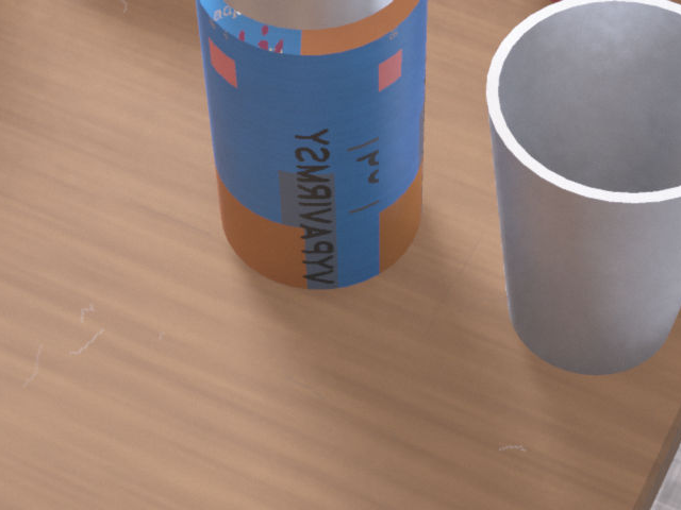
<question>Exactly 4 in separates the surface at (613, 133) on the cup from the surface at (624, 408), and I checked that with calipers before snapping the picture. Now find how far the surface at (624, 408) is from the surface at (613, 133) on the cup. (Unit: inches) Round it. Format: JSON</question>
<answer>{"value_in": 4}</answer>
